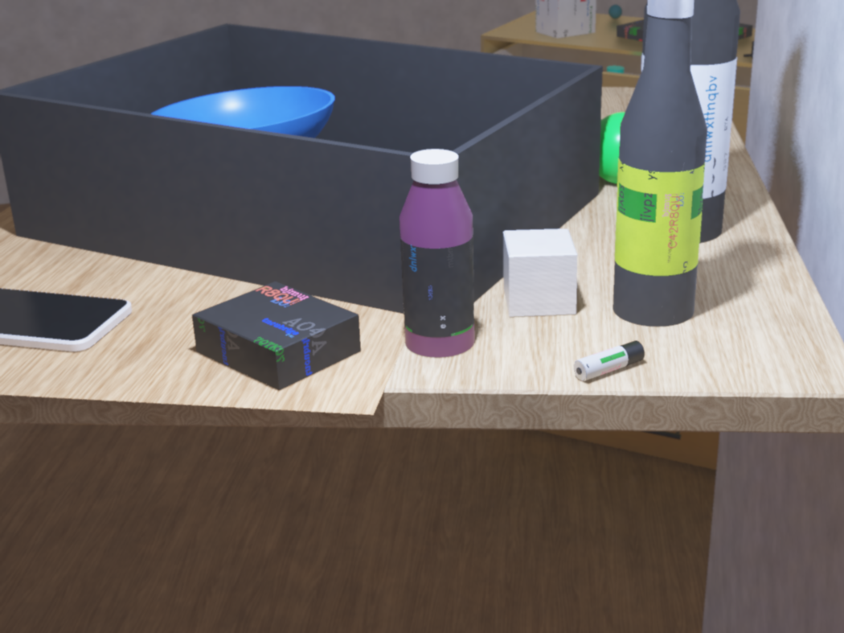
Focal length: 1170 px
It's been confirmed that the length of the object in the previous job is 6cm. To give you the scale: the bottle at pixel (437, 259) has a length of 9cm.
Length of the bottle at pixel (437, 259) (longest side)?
9cm.
